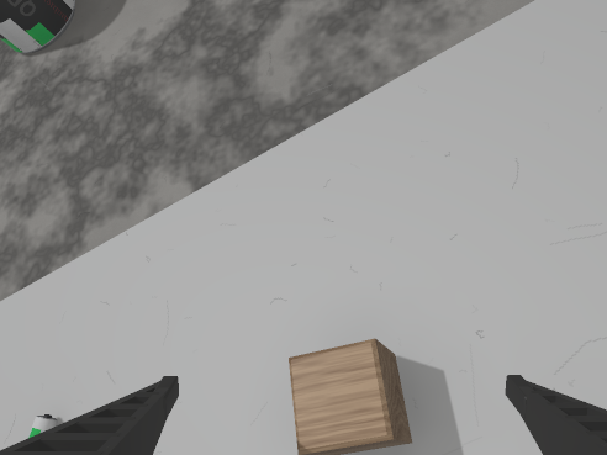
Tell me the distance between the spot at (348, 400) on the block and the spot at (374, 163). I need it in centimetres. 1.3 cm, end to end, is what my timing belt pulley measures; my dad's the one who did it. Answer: 11.9
